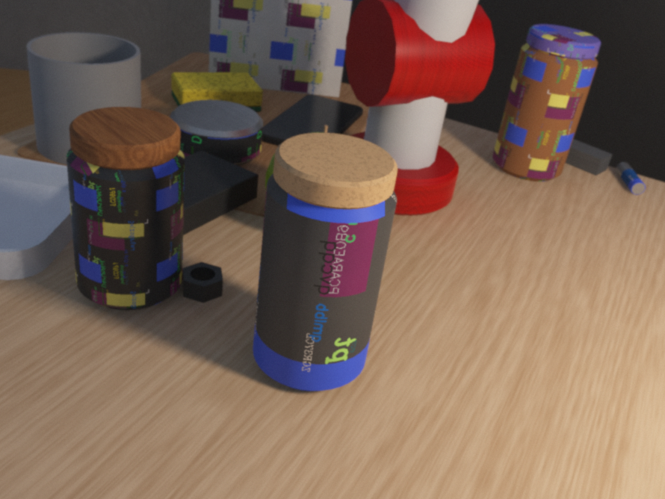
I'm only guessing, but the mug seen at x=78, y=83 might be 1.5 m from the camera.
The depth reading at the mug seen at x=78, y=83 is 0.564 m.
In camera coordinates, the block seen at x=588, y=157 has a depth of 0.738 m.
